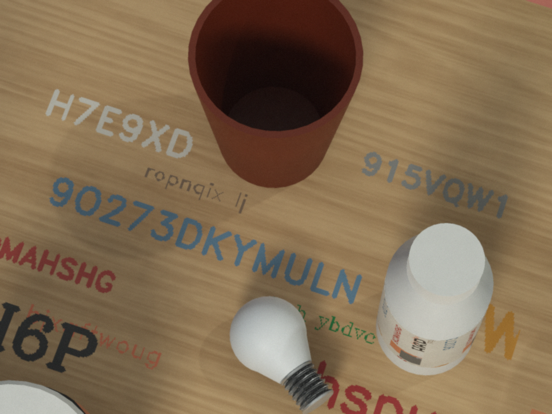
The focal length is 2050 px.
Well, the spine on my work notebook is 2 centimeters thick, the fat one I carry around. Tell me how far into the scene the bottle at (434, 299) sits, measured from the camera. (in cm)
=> 80.9
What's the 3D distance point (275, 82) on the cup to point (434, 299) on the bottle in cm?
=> 16.7
